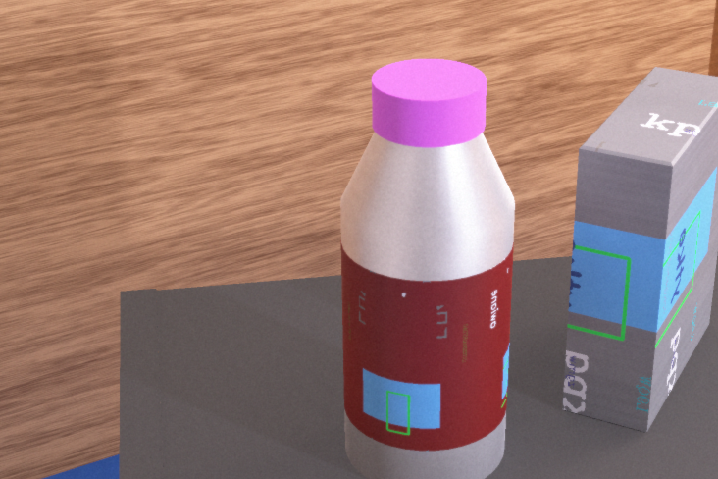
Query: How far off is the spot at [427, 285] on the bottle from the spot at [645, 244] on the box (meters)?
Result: About 0.07 m.
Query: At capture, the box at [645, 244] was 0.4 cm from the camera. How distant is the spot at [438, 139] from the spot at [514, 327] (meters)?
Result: It's about 0.137 m.
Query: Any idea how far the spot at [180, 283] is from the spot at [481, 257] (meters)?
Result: Looks like 0.512 m.
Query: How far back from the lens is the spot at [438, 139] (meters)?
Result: Roughly 0.364 m from the viewpoint.
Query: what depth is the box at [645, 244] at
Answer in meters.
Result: I think there's been a mix-up: it looks like 0.402 m, not 0.4 cm.
